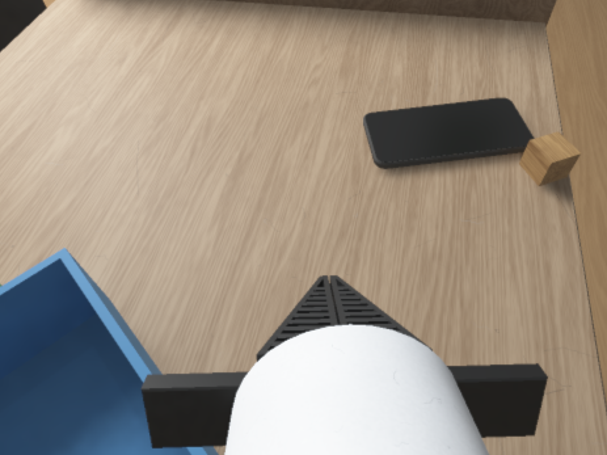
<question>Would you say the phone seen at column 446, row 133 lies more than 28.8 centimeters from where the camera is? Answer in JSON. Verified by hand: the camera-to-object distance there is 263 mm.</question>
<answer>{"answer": false}</answer>
